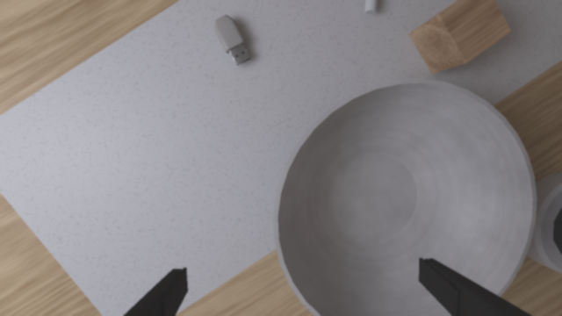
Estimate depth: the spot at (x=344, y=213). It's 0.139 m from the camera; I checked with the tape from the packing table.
0.139 m
